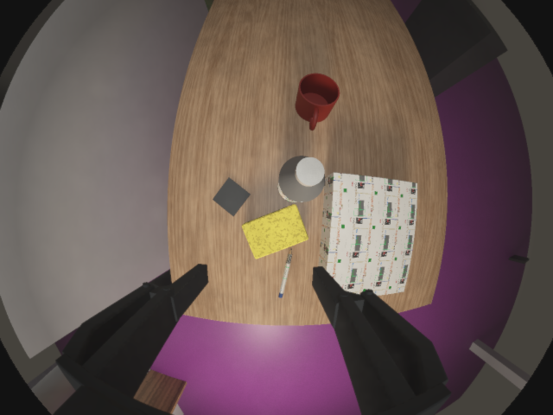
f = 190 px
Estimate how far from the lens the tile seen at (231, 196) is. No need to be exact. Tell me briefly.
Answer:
Somewhere near 16 inches.
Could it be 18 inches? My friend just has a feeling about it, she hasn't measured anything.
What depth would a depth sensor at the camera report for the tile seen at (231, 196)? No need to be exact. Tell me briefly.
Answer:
Estimated at 16 inches.
